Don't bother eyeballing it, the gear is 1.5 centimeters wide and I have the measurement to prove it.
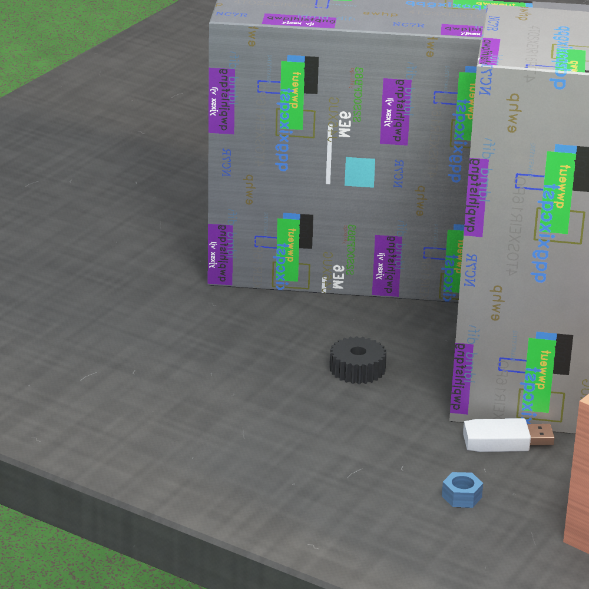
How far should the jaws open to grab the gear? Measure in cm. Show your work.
Physical size ≈ 1.5 cm (from the question)
So the width is 1.5 cm.
